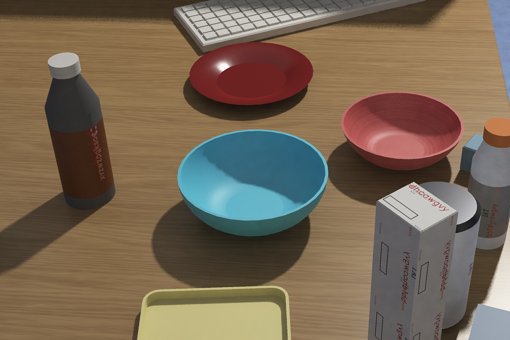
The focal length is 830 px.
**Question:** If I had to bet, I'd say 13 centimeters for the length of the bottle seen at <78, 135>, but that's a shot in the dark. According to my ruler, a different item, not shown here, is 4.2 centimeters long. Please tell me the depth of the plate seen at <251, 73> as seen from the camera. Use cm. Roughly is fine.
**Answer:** 110 centimeters

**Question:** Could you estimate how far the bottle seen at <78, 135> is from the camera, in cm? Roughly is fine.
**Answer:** 83 centimeters

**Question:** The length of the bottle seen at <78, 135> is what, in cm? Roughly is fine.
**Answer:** 17 centimeters

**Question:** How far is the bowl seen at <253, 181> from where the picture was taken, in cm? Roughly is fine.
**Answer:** 91 centimeters

